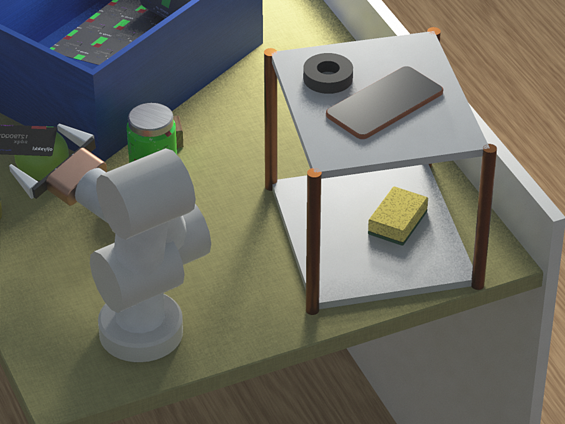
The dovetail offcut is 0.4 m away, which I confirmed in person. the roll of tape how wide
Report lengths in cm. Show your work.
Depth ≈ 269.6 cm
Edge pixels: (303, 73), (352, 73)
Span in the image = 352 − 303 = 49 px
Focal length ≈ 1950 px
Actual span = depth × span in the image / focal length = 269.6 × 49 / 1950 = 6.8 cm
